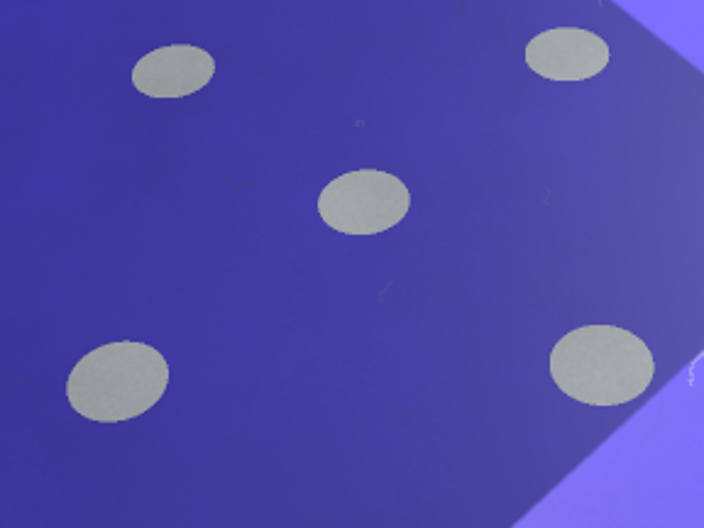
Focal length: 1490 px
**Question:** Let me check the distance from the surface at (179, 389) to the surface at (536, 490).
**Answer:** 61mm

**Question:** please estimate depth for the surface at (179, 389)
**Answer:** 244mm

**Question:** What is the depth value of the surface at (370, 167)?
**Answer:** 276mm

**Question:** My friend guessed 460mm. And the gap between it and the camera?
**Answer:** 276mm

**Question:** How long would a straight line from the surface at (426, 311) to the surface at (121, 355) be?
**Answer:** 51mm

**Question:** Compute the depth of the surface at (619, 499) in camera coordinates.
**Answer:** 222mm

